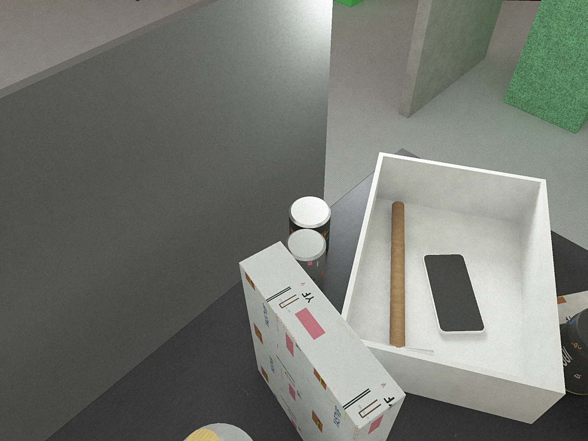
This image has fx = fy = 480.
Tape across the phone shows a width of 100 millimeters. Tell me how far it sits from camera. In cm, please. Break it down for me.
True size = 10.0 cm (from the question)
Edge pixels: (431, 299), (473, 289)
Size in the image = √((473 - 431)² + (299 - 289)²) = 43 px
Distance = focal length × true size / size in the image = 480 × 10.0 / 43 = 111.6 cm
